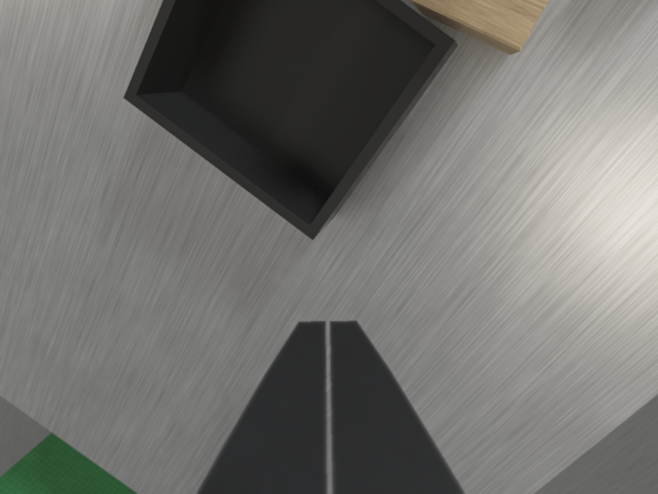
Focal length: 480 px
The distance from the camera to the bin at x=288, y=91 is 31.9 centimeters.
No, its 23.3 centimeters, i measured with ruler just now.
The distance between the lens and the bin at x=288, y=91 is 23.3 centimeters.
